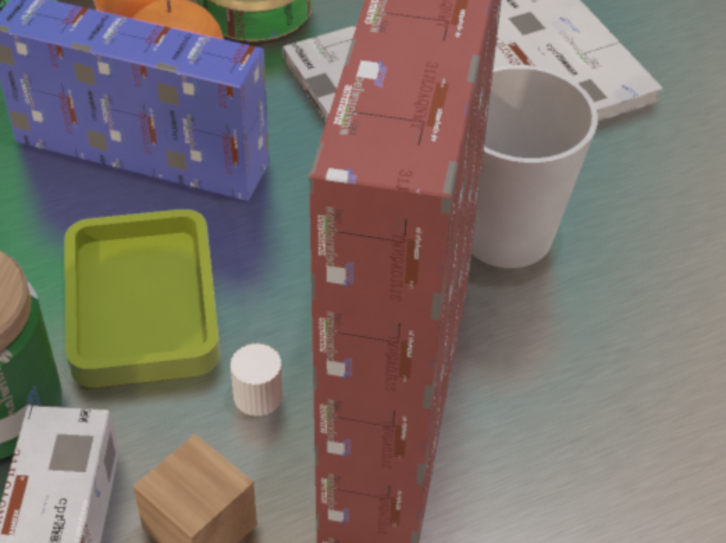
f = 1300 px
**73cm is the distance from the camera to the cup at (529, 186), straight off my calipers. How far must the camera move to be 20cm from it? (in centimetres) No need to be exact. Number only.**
53

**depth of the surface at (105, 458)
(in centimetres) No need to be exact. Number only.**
67

